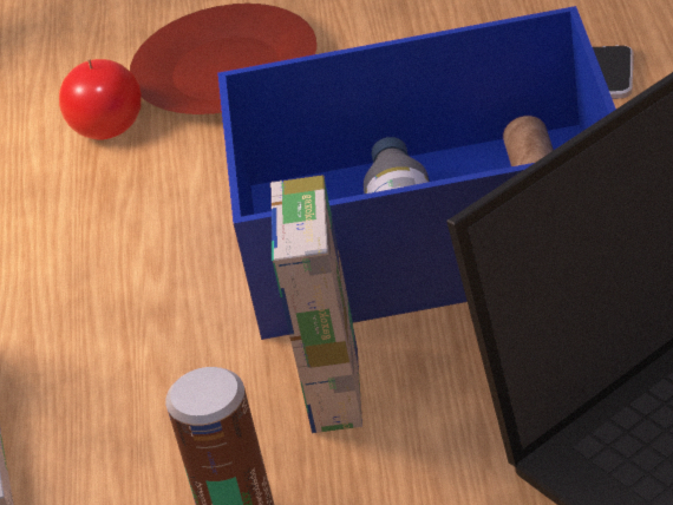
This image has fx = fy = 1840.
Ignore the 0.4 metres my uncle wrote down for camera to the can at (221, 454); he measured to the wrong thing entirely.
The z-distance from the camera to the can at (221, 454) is 1.2 metres.
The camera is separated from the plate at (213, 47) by 1.8 metres.
